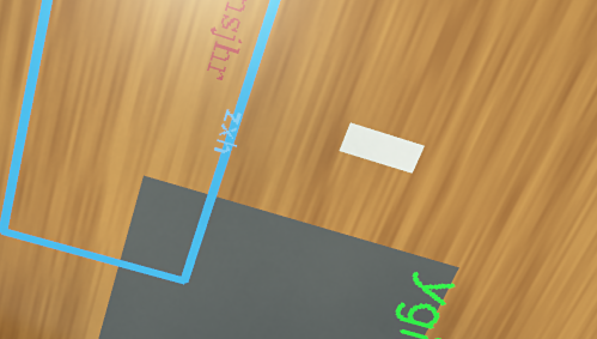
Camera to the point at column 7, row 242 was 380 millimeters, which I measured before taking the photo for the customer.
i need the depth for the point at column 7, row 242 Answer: 380 millimeters, going by the figure you gave.
